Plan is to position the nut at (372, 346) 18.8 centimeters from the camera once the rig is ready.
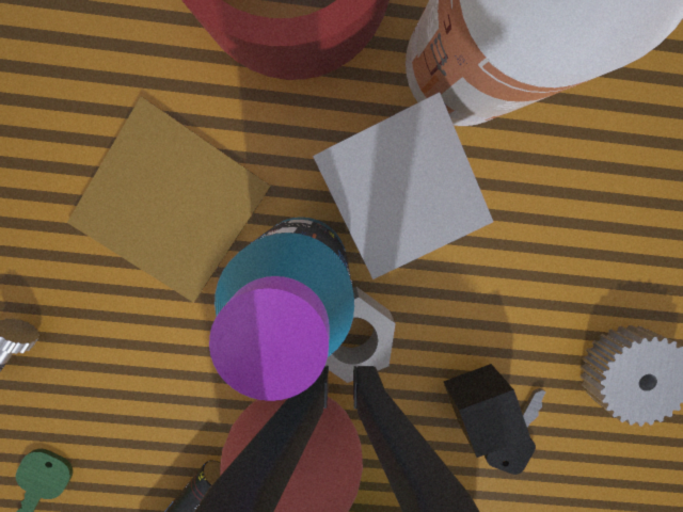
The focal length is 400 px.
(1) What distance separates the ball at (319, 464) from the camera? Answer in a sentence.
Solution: It's 16.3 centimeters away.
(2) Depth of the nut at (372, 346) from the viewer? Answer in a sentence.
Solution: The depth is 20.2 centimeters.
